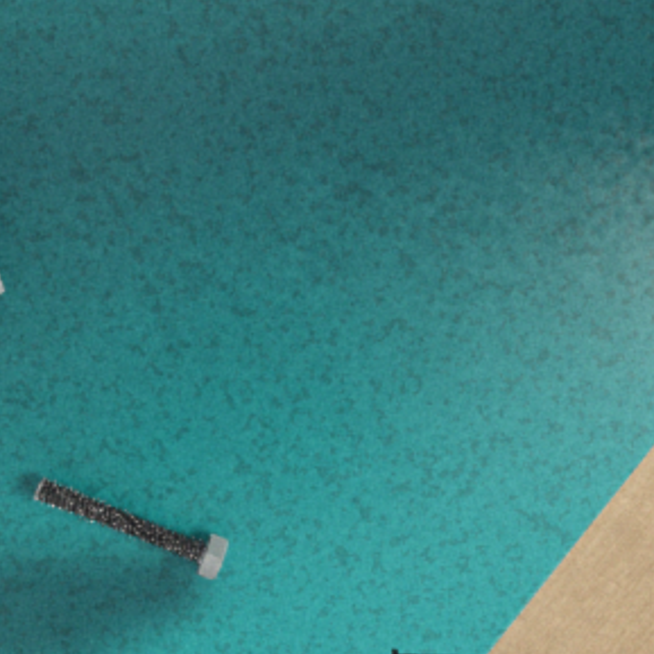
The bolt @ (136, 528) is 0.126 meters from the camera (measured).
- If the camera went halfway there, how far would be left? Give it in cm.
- 6.3 centimeters
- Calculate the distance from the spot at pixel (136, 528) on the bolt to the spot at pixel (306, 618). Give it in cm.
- About 3.4 centimeters
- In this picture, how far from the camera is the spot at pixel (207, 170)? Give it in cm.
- About 12.1 centimeters
